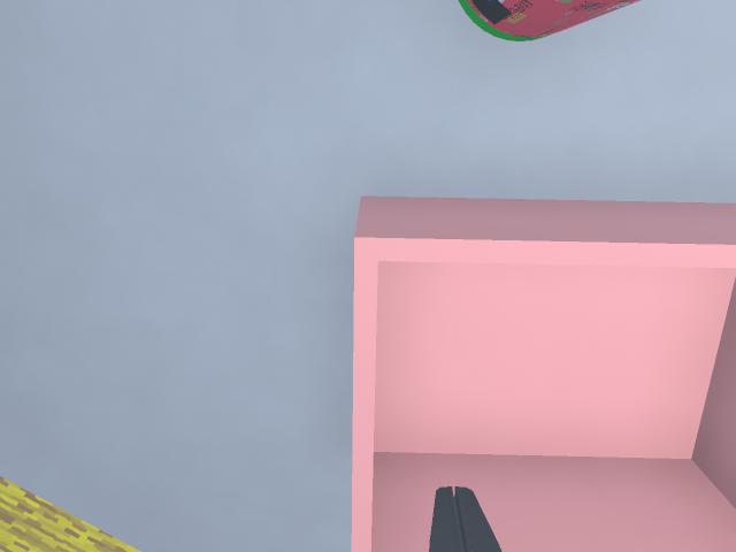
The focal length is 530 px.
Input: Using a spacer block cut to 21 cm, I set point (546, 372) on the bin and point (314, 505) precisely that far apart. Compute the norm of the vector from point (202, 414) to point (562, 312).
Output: roughly 27.2 cm
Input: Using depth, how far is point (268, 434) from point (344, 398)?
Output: roughly 6.6 cm
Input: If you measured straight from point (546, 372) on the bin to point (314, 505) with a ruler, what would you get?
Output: 21 cm
